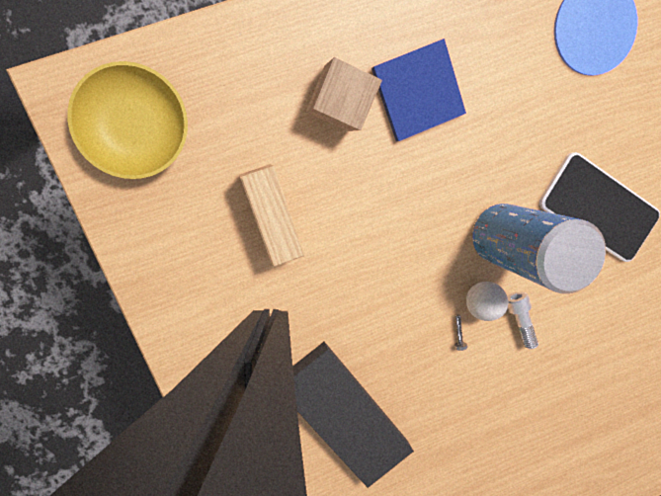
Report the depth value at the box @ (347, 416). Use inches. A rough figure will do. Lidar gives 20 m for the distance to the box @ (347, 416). It looks closer to 20 inches, so I'd double-check that 20 m.
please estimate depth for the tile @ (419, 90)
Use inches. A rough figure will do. 18 inches
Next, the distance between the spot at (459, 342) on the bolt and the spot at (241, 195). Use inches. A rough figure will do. 11 inches
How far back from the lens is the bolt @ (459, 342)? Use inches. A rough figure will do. 21 inches
